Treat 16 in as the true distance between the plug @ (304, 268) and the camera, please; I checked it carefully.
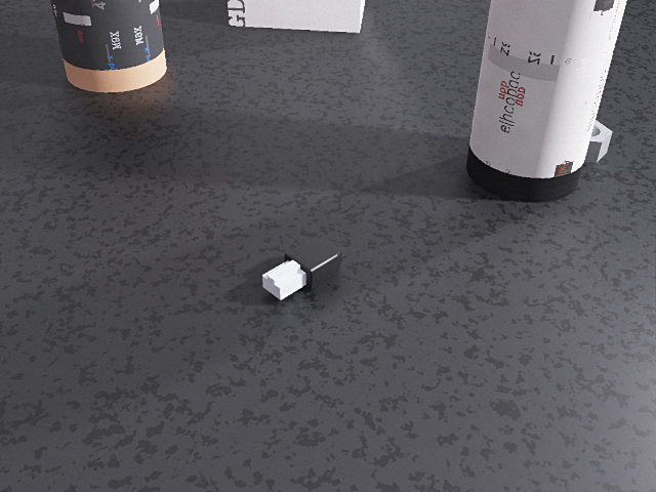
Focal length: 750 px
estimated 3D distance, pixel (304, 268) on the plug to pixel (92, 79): 11.6 in
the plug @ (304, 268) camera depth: 16 in
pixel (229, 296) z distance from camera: 16.1 in
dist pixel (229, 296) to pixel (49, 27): 17 in
